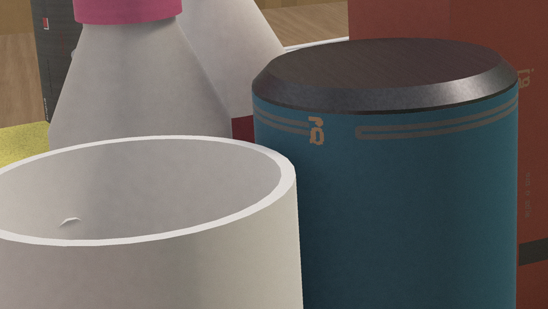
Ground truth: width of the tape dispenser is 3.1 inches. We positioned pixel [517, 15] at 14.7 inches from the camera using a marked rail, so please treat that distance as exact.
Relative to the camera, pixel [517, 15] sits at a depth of 14.7 inches.
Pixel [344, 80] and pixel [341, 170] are 1.1 inches apart.
